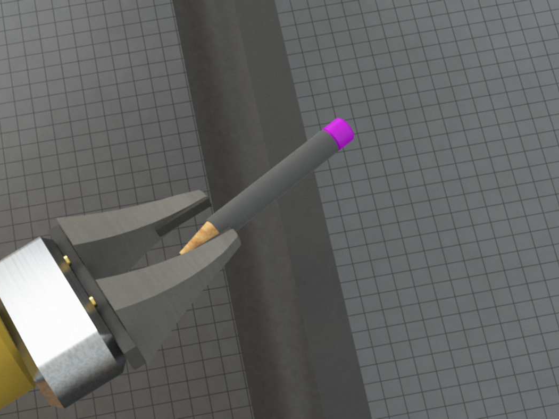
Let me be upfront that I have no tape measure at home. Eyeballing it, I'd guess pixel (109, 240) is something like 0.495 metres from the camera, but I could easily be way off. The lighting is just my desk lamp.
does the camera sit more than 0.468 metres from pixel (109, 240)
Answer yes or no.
Yes.
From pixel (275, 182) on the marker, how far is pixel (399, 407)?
I'd say 0.799 metres.
